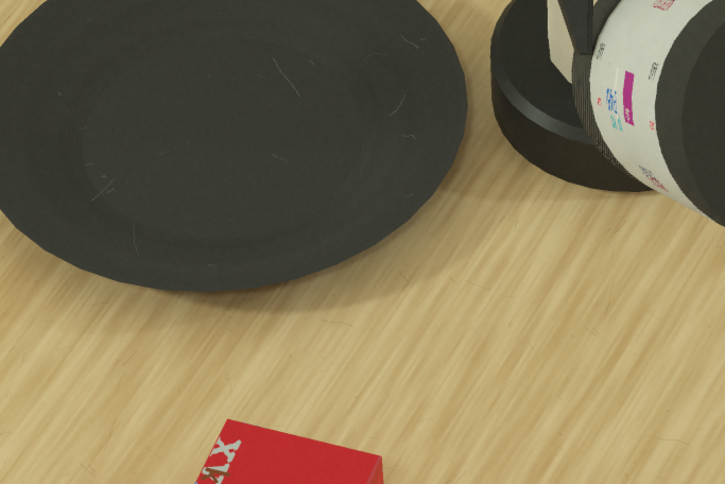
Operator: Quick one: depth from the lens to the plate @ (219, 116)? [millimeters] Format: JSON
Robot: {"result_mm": 1759}
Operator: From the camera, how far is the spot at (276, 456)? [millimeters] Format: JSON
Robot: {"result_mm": 1523}
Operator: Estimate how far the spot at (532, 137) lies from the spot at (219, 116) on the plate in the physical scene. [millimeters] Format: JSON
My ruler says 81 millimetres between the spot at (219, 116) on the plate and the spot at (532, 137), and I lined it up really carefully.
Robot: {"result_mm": 81}
